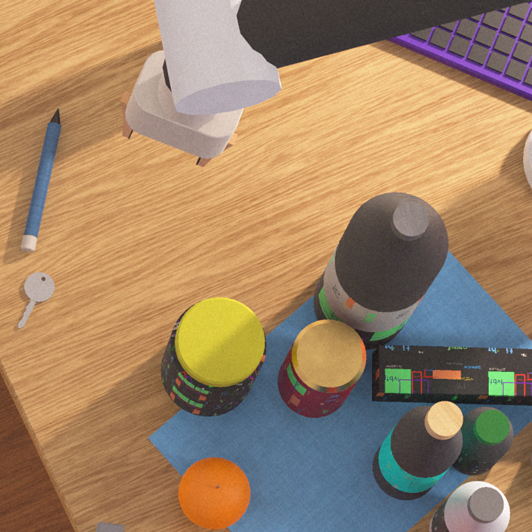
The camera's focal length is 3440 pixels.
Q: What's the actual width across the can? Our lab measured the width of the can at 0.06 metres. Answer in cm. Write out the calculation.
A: Physical size = 6.0 cm (your figure)
Answer: 6.0 cm
